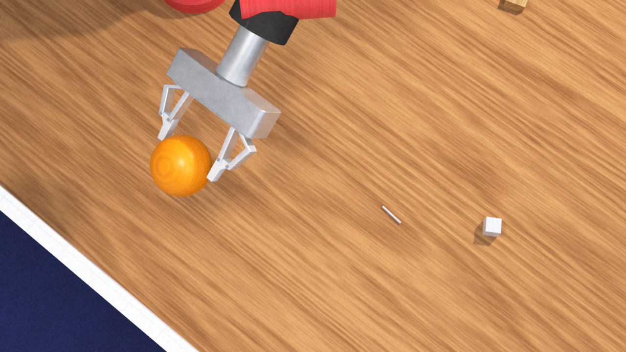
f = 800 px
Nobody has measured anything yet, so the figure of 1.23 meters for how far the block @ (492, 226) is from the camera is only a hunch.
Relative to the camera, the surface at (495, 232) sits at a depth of 1.19 meters.
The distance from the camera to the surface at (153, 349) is 1.75 meters.
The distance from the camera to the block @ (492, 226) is 1.19 meters.
